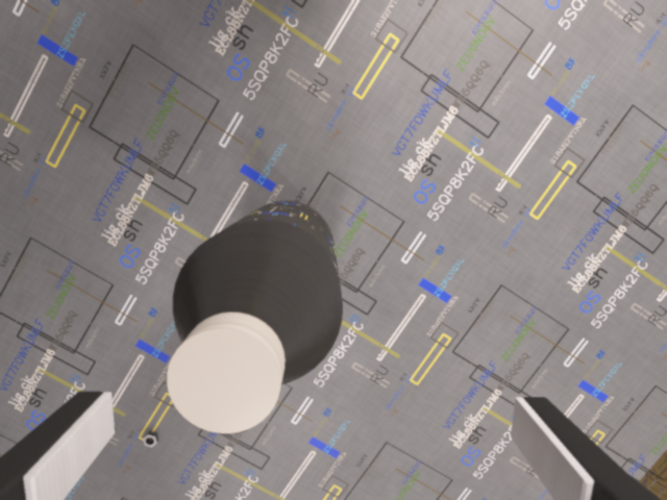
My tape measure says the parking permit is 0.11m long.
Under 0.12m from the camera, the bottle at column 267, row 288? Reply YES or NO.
NO.
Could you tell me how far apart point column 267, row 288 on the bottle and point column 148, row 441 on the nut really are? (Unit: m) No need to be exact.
About 0.27m.
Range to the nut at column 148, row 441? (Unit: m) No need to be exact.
About 0.33m.
